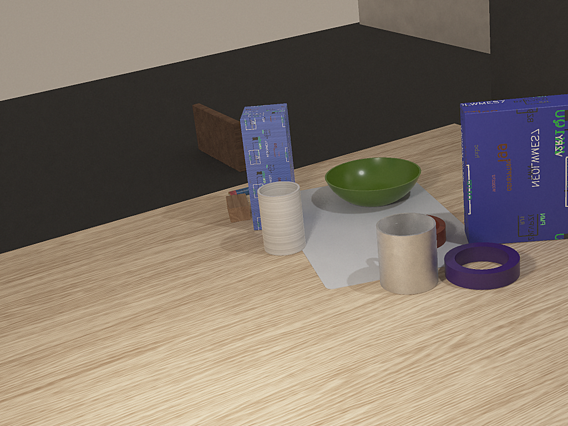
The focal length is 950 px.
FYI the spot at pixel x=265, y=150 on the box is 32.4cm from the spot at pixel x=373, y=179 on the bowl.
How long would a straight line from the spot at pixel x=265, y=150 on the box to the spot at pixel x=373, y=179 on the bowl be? As the crow flies, the spot at pixel x=265, y=150 on the box to the spot at pixel x=373, y=179 on the bowl is 32.4cm.
